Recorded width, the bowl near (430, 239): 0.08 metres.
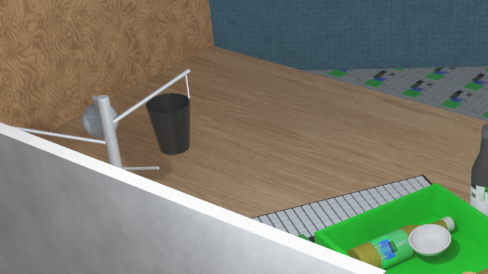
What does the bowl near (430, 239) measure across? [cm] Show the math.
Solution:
Real span = 8.0 cm, as given
So the width is 8.0 cm.
